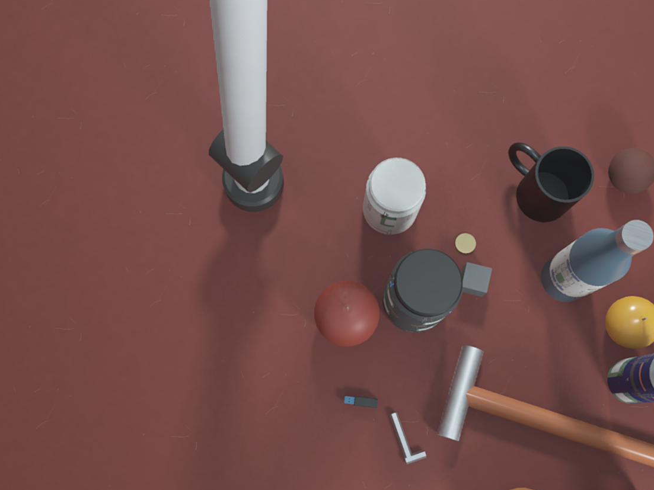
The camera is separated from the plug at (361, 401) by 93 cm.
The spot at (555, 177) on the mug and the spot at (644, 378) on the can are 29 cm apart.
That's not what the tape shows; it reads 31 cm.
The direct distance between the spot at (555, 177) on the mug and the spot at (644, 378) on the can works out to 31 cm.
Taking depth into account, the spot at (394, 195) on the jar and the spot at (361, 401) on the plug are 27 cm apart.
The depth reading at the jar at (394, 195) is 95 cm.
